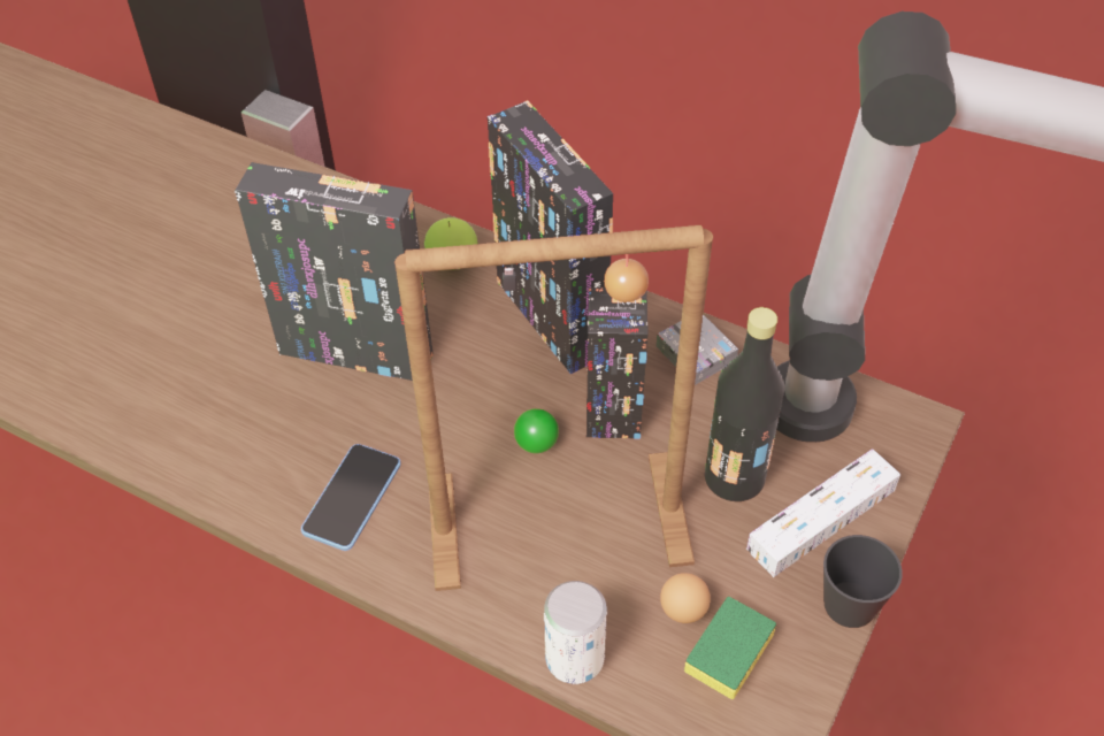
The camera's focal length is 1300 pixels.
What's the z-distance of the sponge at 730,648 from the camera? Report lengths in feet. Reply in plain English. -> It's 4.7 feet away.
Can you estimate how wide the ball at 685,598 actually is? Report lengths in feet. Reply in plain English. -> Probably around 0.2 feet.
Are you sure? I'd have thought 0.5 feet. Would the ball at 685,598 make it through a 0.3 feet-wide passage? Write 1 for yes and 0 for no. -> 1
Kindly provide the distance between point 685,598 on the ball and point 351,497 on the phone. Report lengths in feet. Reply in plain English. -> Looks like 1.4 feet.
